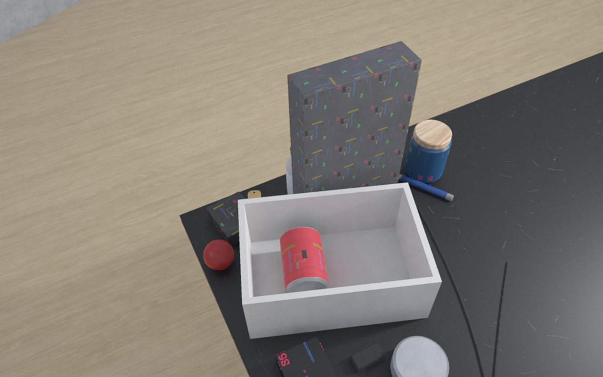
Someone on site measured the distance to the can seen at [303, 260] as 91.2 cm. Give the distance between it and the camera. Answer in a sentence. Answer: Along the camera's viewing axis, the can seen at [303, 260] is 91.2 cm out.
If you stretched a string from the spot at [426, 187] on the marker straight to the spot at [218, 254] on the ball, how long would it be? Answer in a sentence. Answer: The segment joining the spot at [426, 187] on the marker and the spot at [218, 254] on the ball has a length of 49 cm.
